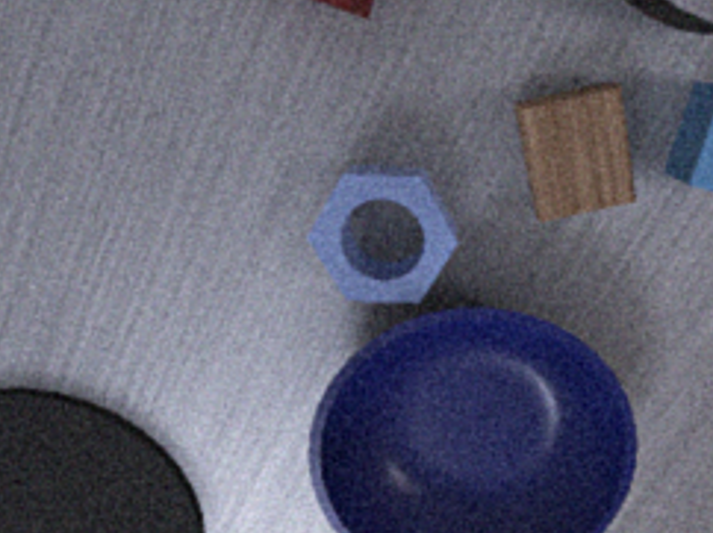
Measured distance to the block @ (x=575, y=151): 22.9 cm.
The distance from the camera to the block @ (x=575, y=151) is 22.9 cm.
